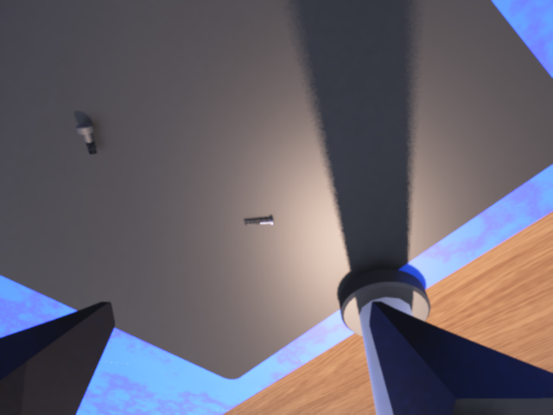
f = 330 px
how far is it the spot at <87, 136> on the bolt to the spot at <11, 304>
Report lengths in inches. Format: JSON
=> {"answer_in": 11.1}
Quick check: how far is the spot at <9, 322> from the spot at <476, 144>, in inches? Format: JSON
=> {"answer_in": 21.9}
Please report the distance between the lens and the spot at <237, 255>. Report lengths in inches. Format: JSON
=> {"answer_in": 13}
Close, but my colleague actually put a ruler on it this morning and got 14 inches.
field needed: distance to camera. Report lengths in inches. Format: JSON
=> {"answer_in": 14}
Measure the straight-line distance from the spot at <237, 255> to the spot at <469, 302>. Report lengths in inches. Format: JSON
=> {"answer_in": 52.9}
